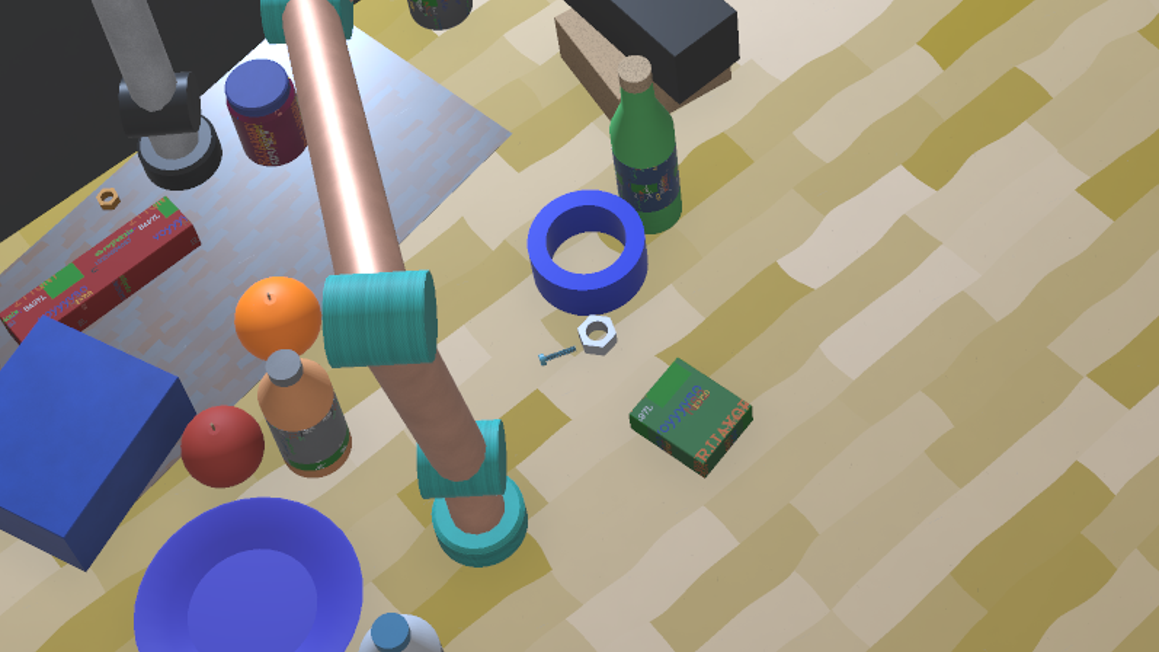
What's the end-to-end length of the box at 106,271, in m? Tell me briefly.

Estimated 0.2 m.

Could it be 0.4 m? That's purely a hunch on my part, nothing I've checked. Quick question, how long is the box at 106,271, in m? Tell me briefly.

That's around 0.2 m.

